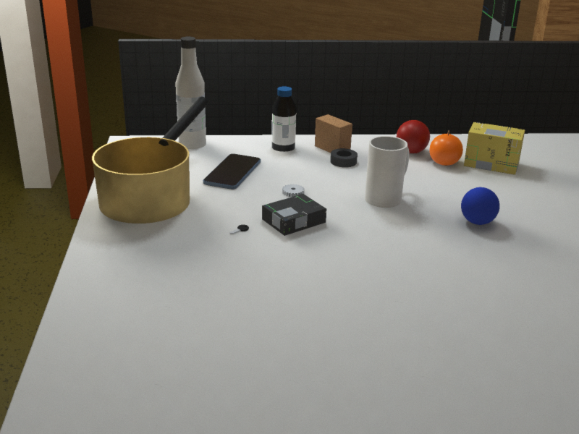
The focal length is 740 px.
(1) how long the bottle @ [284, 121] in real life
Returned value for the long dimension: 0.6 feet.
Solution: 0.6 feet.
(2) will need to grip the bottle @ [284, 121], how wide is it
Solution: 0.2 feet.
